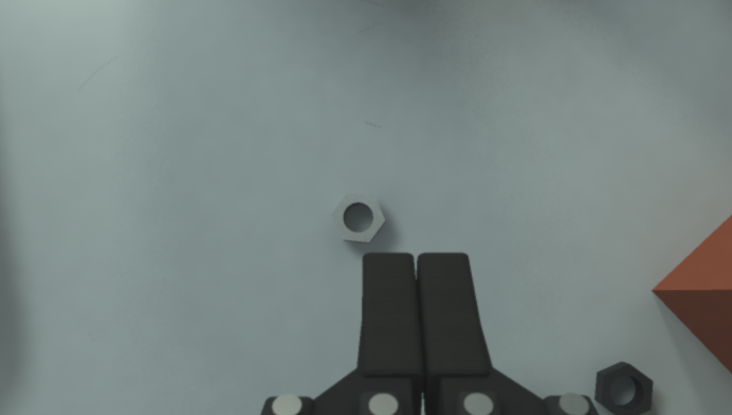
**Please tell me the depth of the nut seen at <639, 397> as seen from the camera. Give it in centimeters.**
Roughly 18.1 centimetres.

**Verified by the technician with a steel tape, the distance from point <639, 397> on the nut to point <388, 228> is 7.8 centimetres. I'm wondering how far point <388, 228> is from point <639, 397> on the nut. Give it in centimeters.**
7.8 centimetres, as you mentioned.

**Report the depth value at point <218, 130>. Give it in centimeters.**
19.4 centimetres.

